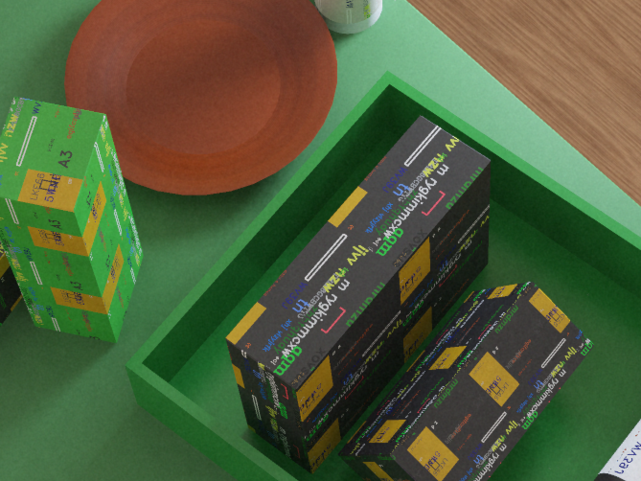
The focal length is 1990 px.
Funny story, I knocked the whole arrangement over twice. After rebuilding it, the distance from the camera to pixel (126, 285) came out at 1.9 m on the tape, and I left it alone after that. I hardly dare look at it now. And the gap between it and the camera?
1.9 m

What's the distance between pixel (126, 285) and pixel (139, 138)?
about 0.17 m

